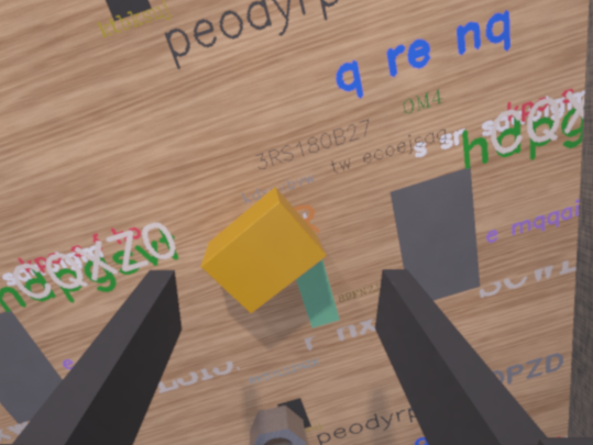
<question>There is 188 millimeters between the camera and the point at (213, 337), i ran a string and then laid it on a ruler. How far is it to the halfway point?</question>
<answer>94 millimeters</answer>
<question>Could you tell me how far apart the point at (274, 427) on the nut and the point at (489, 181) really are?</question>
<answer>189 millimeters</answer>
